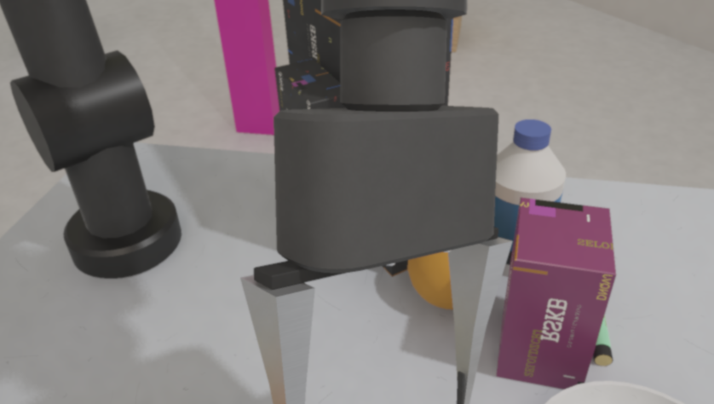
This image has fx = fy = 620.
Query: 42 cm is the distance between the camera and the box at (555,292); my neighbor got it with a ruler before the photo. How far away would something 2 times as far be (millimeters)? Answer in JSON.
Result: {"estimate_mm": 840}
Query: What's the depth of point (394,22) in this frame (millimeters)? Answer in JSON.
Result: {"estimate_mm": 247}
